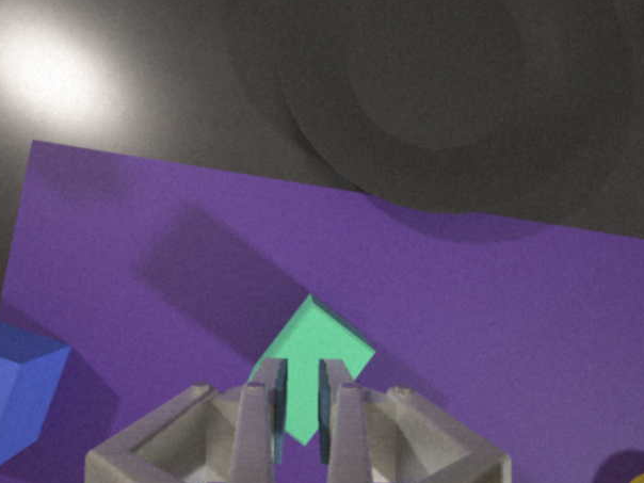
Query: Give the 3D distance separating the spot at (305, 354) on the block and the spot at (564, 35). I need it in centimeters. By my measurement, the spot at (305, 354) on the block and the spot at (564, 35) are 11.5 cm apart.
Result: Straight line: 11.5 cm.
